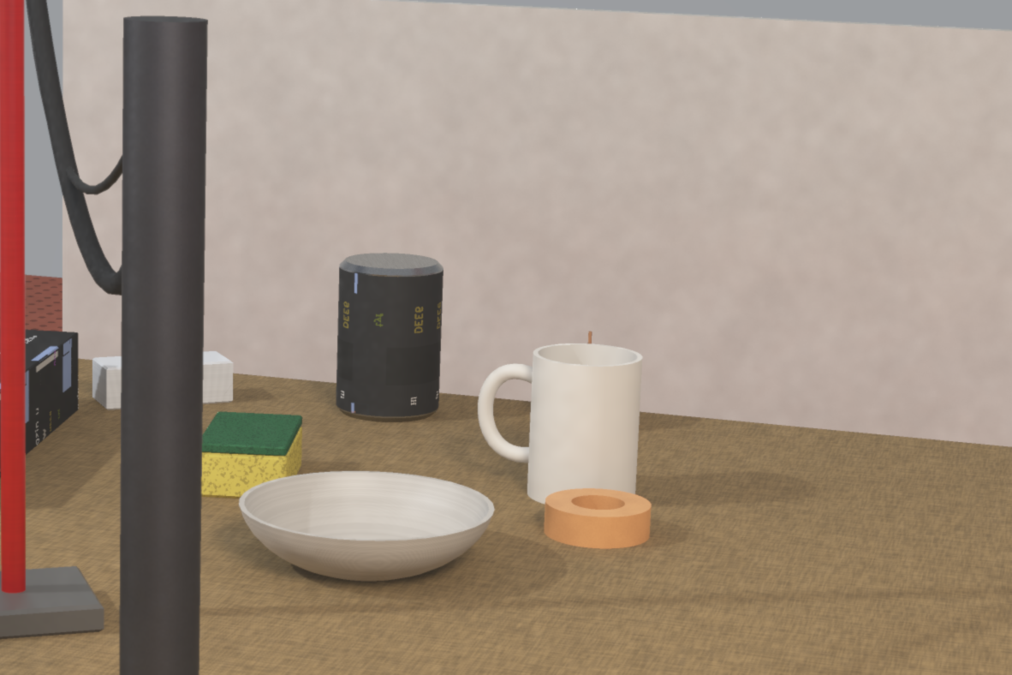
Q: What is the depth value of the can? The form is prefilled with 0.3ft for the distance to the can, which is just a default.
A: about 5.4ft
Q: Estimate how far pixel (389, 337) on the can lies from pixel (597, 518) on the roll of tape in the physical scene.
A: about 1ft
